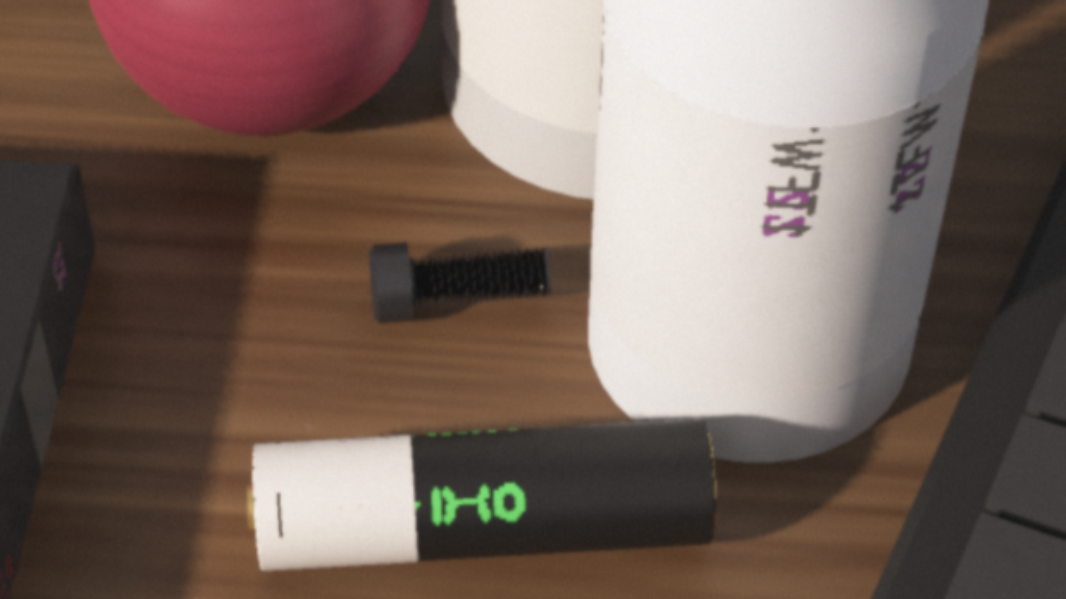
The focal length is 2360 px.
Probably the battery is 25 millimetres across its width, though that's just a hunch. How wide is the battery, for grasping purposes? 18 millimetres, roughly.
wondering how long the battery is 66 millimetres, roughly.
